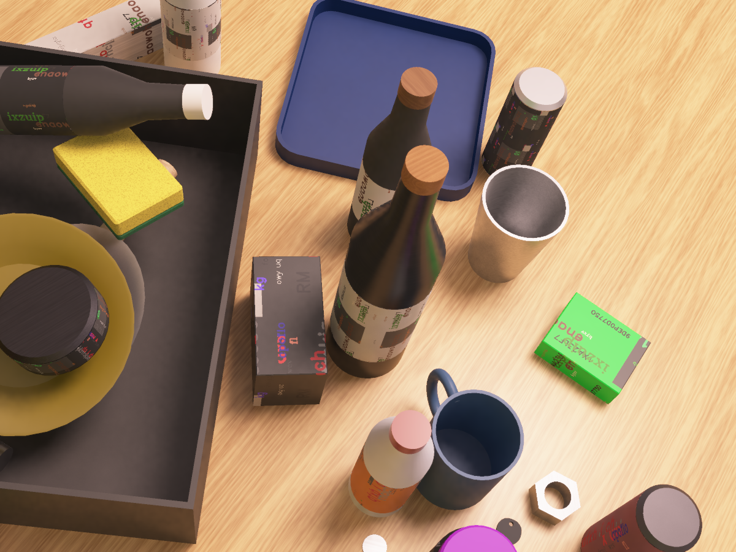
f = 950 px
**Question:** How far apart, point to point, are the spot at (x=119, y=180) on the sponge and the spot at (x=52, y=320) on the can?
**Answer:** Roughly 0.143 meters.

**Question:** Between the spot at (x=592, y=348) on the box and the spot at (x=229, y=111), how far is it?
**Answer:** Roughly 0.416 meters.

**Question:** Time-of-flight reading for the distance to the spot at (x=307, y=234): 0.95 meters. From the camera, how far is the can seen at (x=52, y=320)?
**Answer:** Roughly 0.741 meters.

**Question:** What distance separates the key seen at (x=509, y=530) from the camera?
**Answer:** Roughly 0.837 meters.

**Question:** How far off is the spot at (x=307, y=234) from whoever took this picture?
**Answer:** 0.95 meters.

